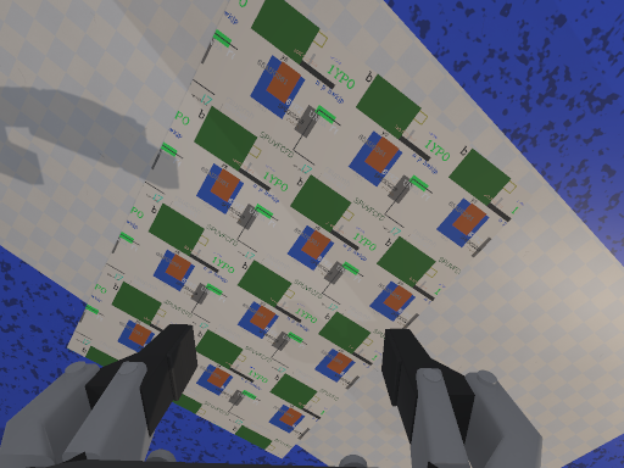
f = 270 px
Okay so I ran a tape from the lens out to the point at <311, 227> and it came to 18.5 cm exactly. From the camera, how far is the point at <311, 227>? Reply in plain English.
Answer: It's 18.5 cm, as stated.
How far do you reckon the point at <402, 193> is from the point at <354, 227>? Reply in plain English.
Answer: I get 3.8 cm.
